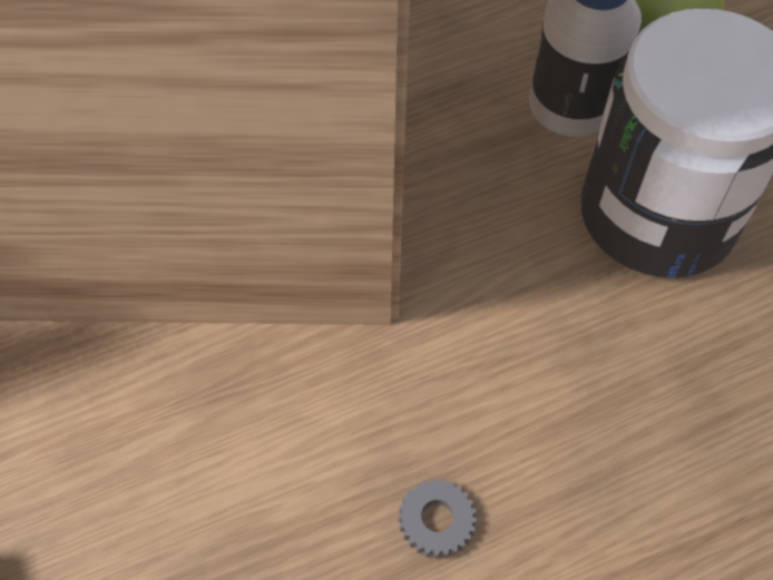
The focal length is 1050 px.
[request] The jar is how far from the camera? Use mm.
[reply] Roughly 442 millimeters.
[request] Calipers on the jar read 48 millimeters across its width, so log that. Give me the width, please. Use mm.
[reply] 48 millimeters.
